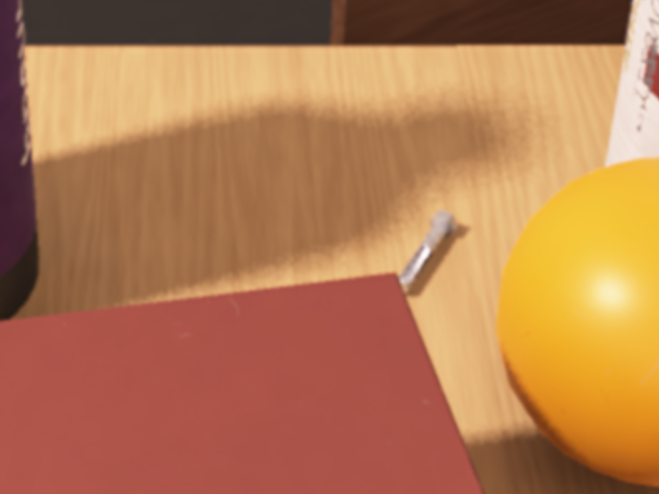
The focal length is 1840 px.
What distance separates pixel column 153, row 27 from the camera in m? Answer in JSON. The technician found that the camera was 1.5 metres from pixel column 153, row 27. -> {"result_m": 1.5}
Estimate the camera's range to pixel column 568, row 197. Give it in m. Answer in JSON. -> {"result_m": 0.299}
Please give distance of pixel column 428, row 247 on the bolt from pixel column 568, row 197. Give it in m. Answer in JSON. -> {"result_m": 0.057}
